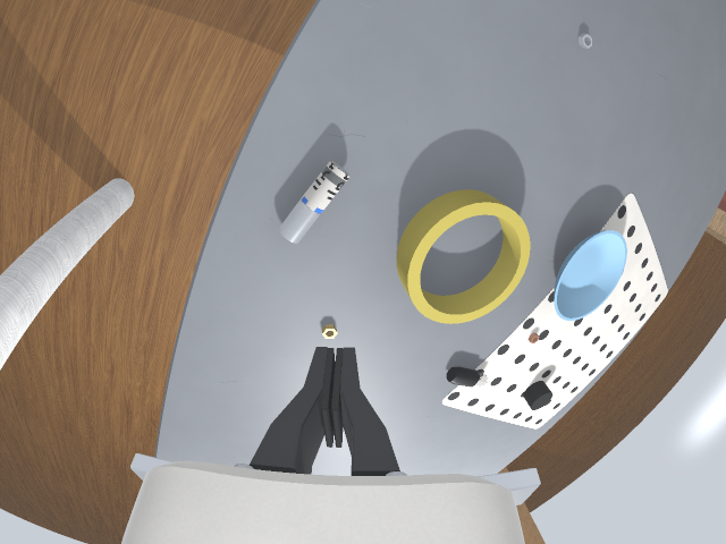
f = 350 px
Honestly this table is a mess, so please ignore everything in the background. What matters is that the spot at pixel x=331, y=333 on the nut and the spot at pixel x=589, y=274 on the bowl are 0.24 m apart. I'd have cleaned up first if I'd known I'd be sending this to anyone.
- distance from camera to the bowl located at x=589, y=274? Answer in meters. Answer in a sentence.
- It's 0.278 m away.
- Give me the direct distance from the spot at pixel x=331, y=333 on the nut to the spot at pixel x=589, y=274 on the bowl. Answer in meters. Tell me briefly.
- From what you told me, 0.24 m.
